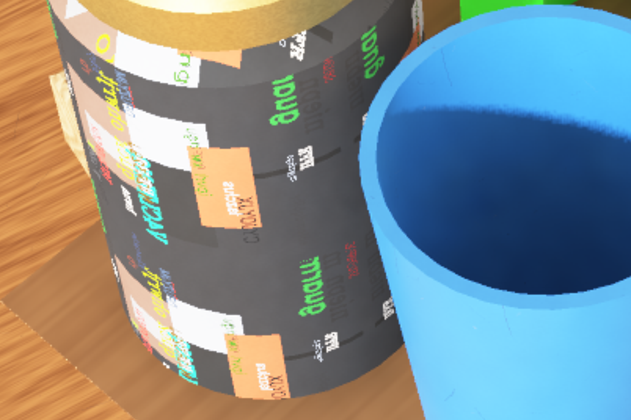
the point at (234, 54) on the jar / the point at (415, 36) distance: 4.5 centimetres.
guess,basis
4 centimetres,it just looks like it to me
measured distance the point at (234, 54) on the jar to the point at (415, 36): 4.5 centimetres.
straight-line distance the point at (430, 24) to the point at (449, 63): 14.2 centimetres.
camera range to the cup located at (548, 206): 55.3 centimetres.
